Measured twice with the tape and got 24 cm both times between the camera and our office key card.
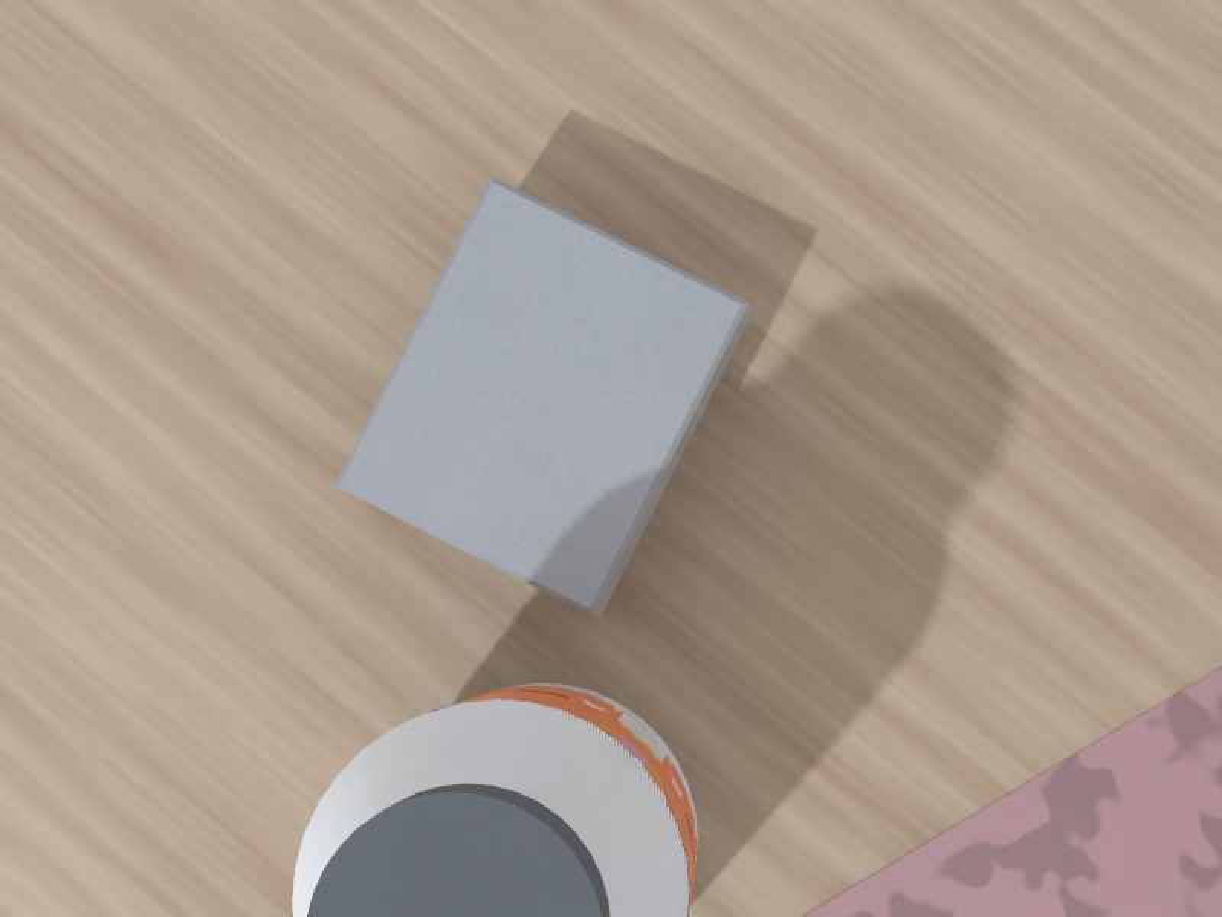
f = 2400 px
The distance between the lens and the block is 33 cm.
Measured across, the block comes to 4 cm.
